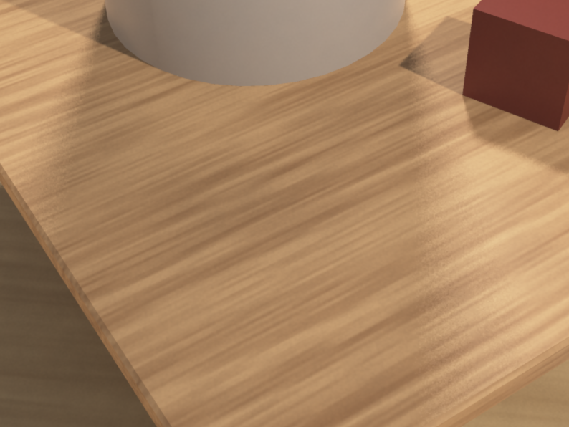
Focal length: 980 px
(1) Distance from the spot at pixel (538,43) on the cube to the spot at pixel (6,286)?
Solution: 6.9 inches
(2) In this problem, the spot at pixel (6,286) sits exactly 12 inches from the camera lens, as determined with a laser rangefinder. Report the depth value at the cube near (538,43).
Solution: 9 inches
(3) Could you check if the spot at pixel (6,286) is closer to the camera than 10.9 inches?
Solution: nope
